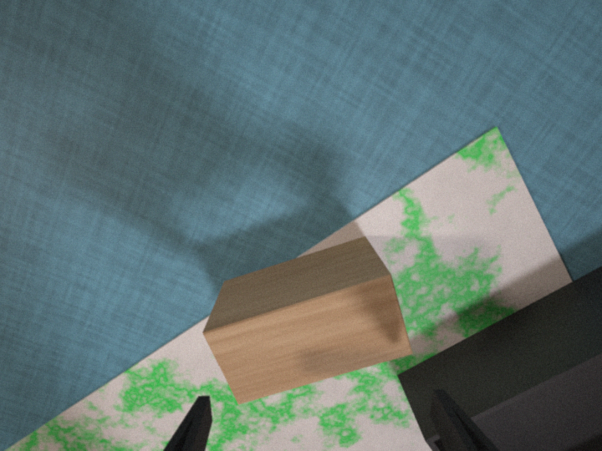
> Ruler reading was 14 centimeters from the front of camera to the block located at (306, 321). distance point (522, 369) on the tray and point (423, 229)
8.9 centimeters
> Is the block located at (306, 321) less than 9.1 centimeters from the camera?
no
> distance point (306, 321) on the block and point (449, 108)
12.8 centimeters
